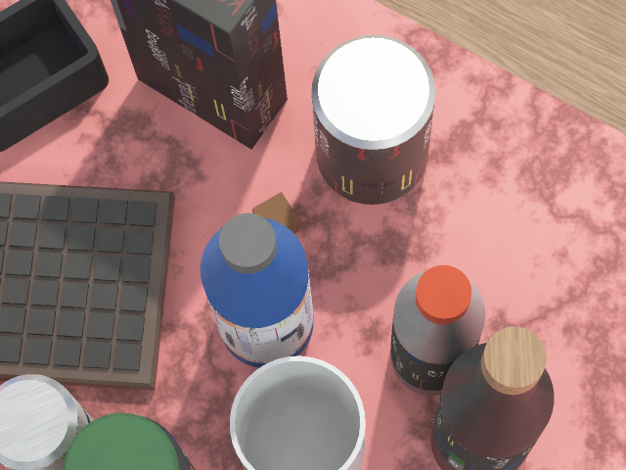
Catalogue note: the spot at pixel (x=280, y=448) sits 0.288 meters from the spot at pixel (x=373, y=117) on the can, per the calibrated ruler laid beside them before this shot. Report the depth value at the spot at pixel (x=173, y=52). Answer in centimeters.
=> roughly 124.3 cm
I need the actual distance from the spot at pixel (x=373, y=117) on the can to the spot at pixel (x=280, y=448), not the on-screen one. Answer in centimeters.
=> 28.8 cm
